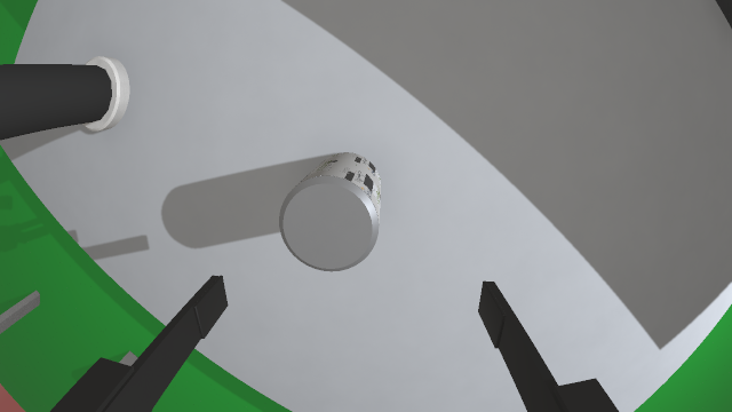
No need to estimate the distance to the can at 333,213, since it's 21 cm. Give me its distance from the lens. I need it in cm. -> 21 cm
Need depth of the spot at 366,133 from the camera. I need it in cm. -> 31.3 cm
